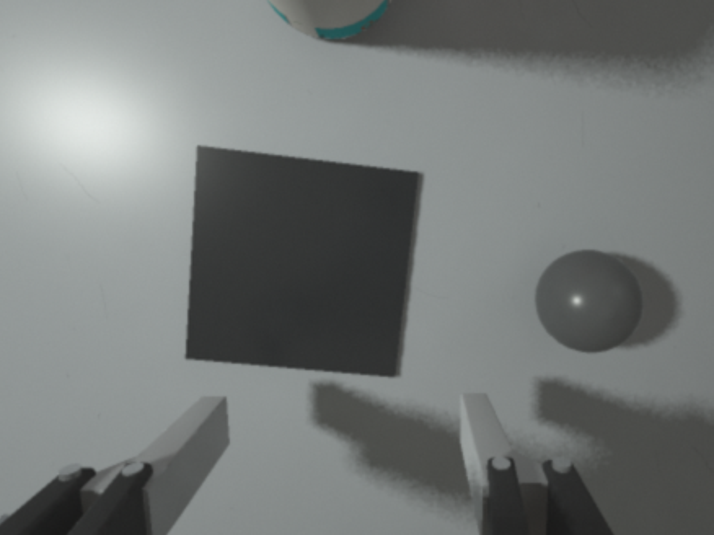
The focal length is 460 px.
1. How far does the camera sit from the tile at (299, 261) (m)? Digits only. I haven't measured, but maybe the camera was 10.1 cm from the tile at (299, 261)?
0.194
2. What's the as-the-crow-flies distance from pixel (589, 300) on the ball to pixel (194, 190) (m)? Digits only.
0.156
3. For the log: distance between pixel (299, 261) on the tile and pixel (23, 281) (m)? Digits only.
0.111
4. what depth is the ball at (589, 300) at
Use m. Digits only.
0.152
